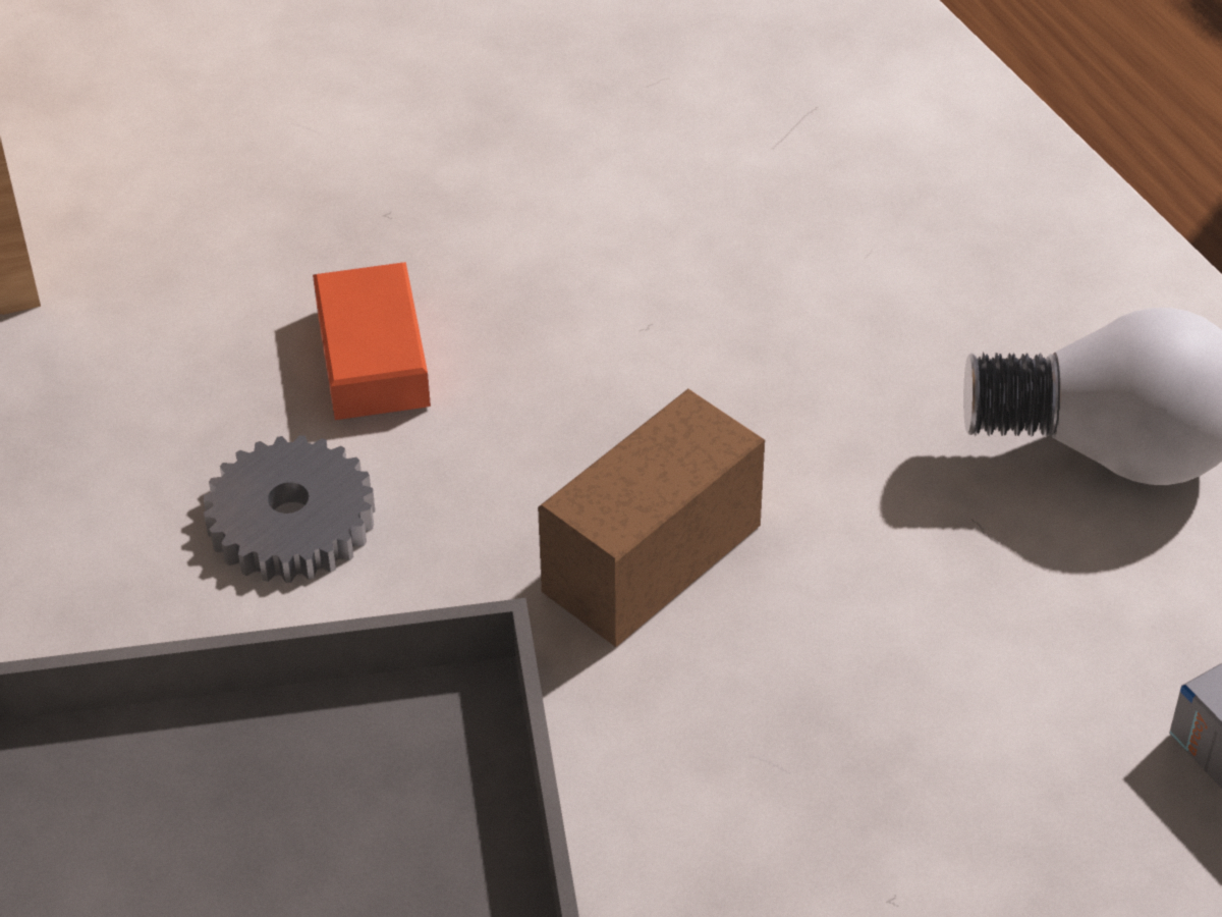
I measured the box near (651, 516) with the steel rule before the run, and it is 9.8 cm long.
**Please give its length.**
The overall length of the box near (651, 516) works out to 9.8 cm.

